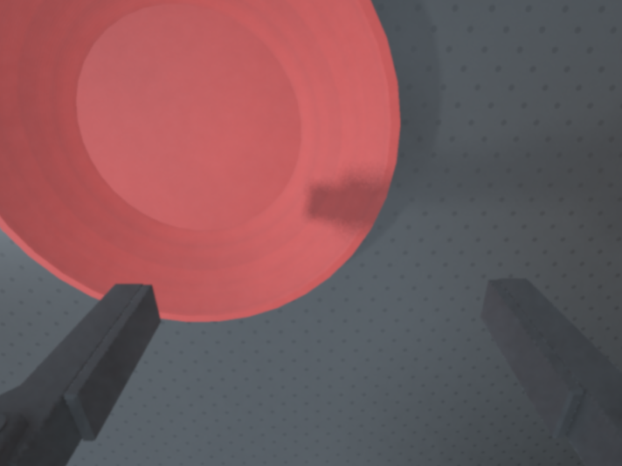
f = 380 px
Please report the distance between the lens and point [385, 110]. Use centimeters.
Maybe 12.4 cm.

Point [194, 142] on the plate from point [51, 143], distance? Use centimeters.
Looks like 5.1 cm.

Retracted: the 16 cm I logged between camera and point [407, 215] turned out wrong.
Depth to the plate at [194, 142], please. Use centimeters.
14.7 cm.

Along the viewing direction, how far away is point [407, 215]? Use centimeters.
16.6 cm from the camera.

